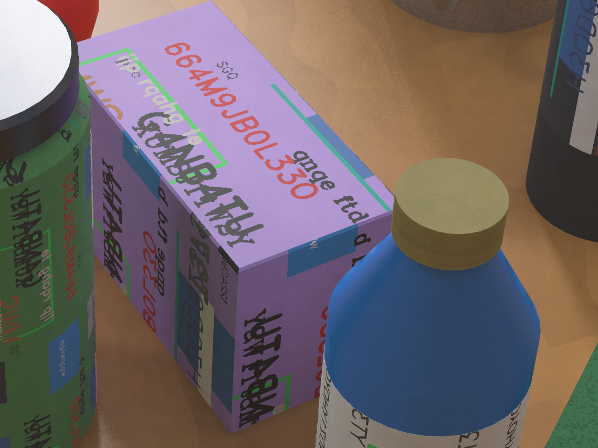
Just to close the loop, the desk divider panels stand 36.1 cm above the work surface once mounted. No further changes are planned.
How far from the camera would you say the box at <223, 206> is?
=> 62.2 cm
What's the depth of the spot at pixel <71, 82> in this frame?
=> 55 cm
